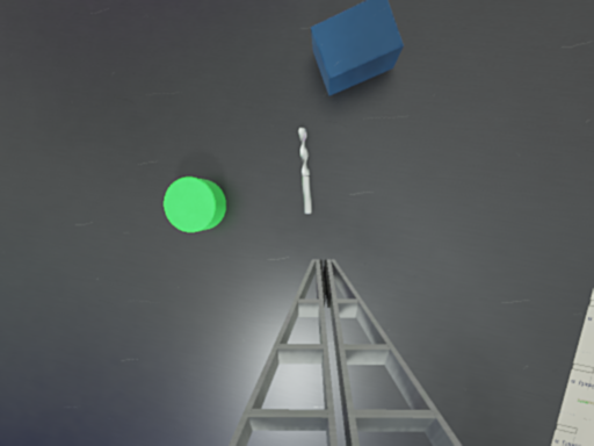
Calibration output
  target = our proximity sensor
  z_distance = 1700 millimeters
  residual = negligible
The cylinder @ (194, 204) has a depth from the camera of 202 millimeters.
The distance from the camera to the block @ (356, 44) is 170 millimeters.
